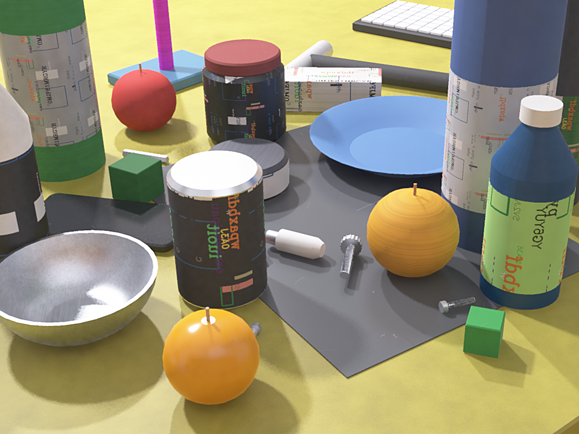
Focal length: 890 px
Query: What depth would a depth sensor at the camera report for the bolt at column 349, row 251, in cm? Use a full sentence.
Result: Seen from the camera, the bolt at column 349, row 251 lies at a depth of 75.9 cm.
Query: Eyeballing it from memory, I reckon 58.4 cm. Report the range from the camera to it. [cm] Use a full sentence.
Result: In camera coordinates, the bolt at column 349, row 251 has a depth of 75.9 cm.
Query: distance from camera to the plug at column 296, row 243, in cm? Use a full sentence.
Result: Relative to the camera, the plug at column 296, row 243 sits at a depth of 77 cm.
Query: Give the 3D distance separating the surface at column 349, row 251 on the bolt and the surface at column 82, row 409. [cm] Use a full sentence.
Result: In the real scene, the surface at column 349, row 251 on the bolt and the surface at column 82, row 409 are separated by 26.2 cm, point to point.
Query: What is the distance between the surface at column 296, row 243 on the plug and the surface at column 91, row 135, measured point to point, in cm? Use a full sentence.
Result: Measured point to point, the surface at column 296, row 243 on the plug and the surface at column 91, row 135 are 27.7 cm apart.
